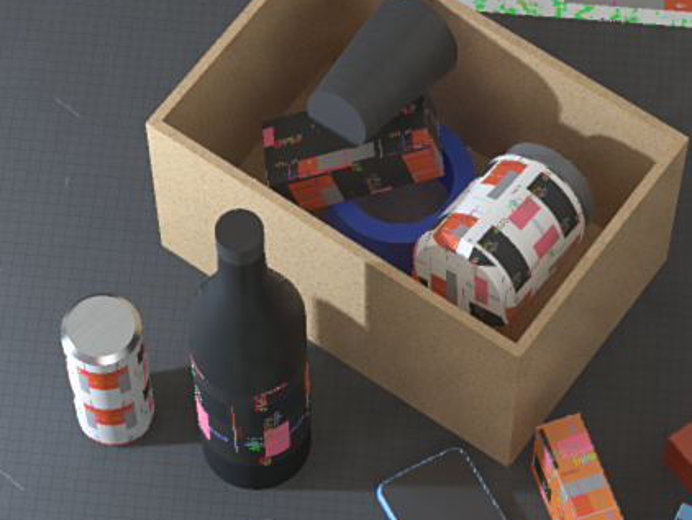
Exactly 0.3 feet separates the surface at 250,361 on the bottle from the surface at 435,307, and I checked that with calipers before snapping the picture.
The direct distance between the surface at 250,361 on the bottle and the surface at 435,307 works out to 0.3 feet.
